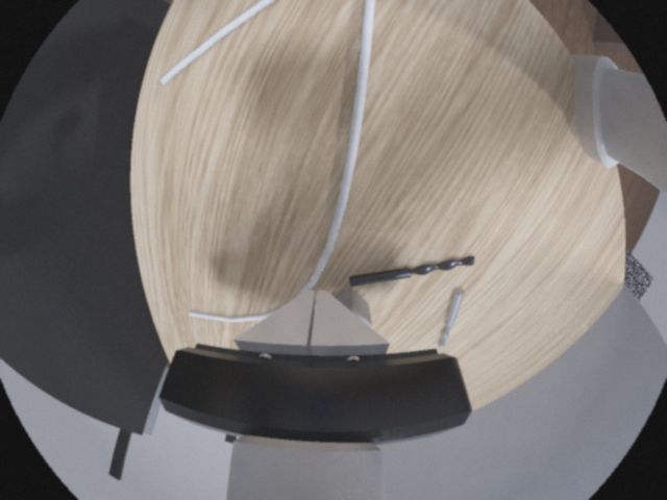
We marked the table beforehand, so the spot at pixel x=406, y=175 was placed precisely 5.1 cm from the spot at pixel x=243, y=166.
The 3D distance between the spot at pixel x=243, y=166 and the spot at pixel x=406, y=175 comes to 5.1 cm.
